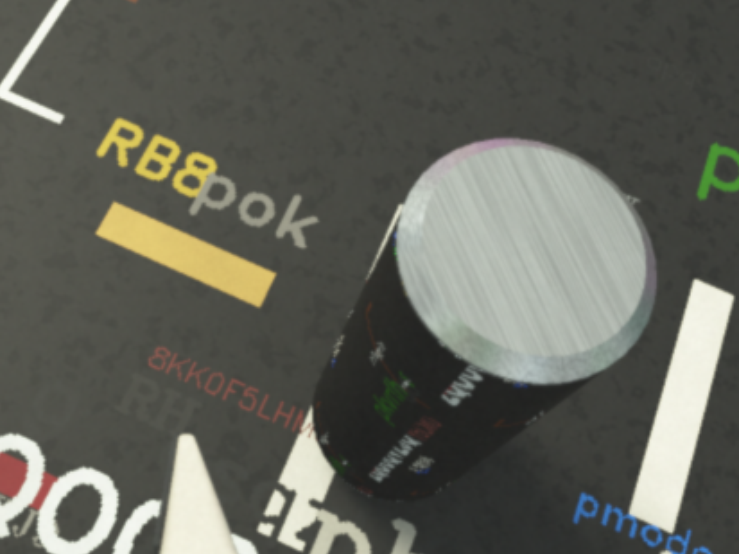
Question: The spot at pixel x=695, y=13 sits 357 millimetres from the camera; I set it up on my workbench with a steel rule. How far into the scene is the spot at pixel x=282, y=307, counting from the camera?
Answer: 287 millimetres.

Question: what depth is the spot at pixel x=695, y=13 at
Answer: 357 millimetres.

